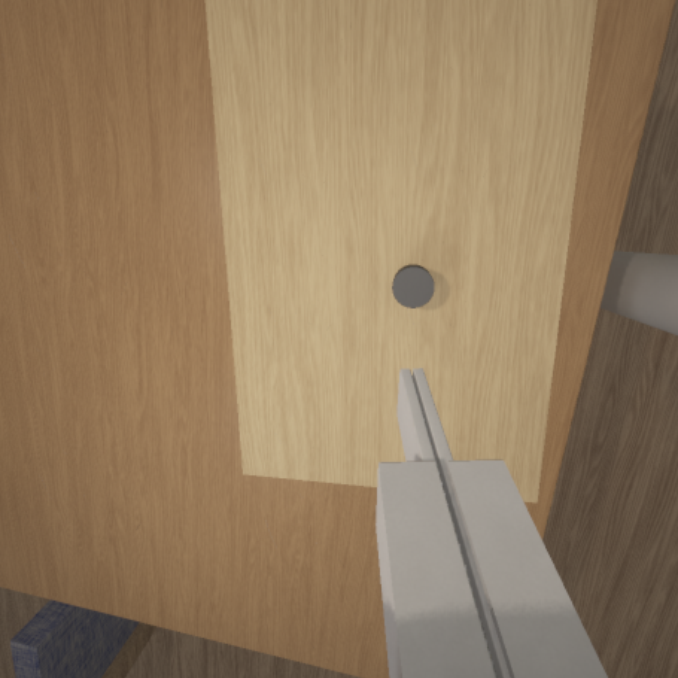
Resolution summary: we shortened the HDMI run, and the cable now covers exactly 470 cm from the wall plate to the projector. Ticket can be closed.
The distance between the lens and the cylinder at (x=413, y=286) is 37.9 cm.
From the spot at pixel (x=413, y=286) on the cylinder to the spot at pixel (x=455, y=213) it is 9.5 cm.
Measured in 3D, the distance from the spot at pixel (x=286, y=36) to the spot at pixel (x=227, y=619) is 81.8 cm.
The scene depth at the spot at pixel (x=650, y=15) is 31.2 cm.
